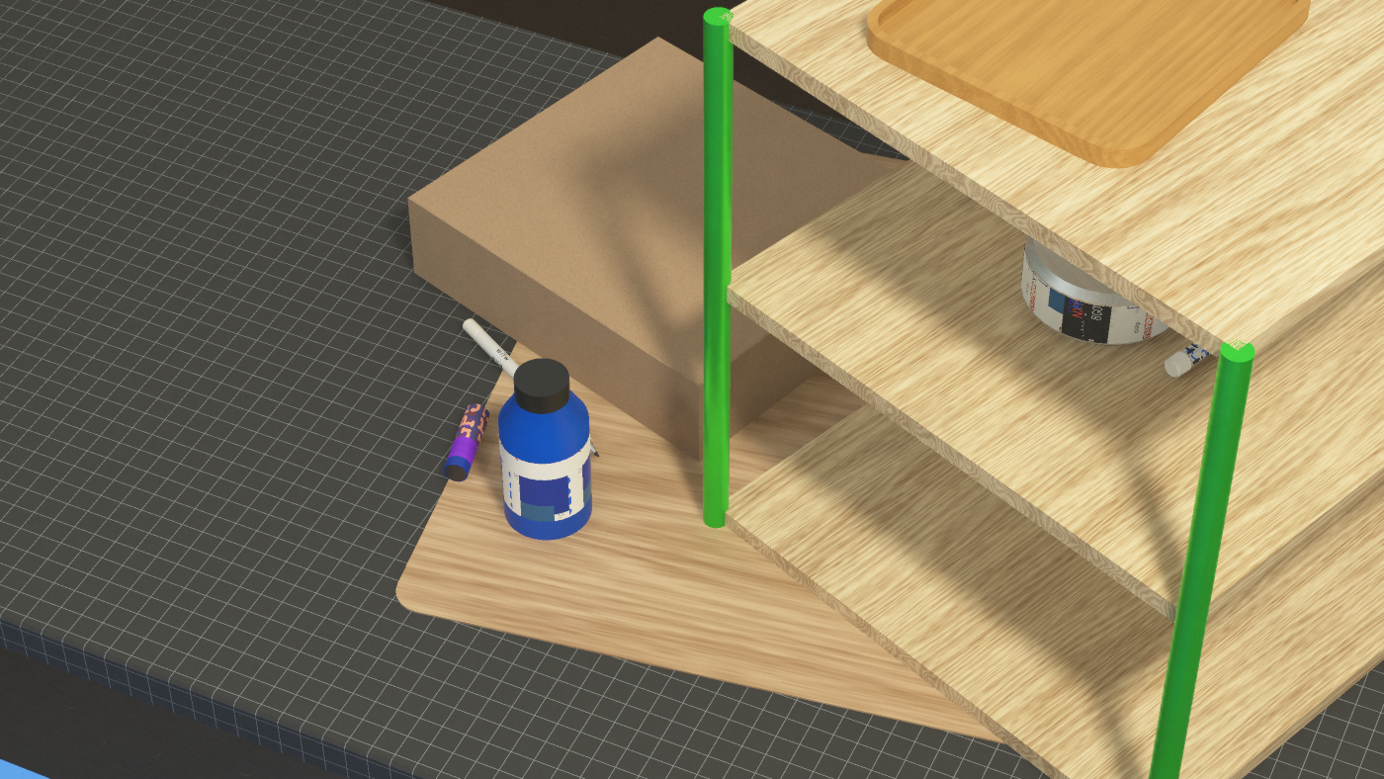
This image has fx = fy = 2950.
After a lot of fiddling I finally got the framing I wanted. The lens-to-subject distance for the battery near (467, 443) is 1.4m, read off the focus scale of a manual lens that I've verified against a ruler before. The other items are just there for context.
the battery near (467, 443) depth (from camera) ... 1.4m
